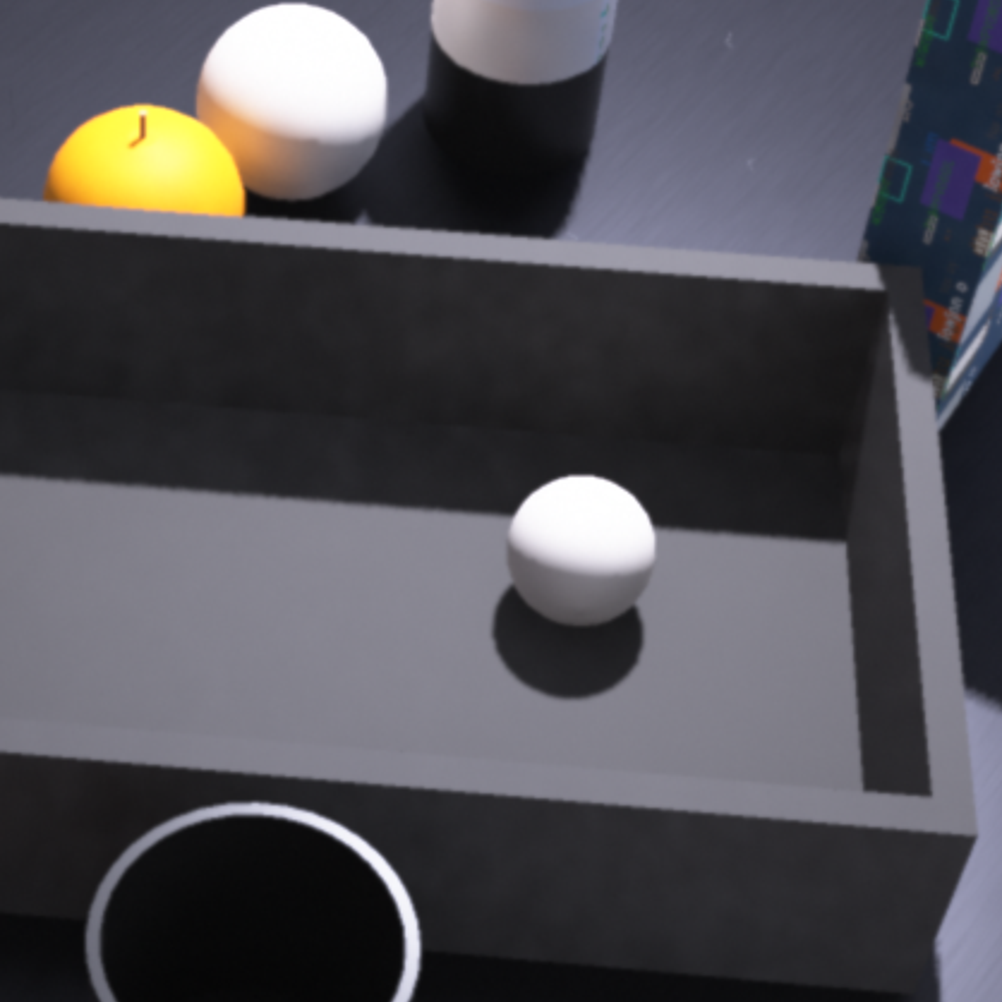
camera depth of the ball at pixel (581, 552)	78.7 centimeters
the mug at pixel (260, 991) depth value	73.7 centimeters
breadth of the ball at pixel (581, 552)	4.1 centimeters
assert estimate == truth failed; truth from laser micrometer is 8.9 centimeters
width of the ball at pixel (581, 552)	8.9 centimeters
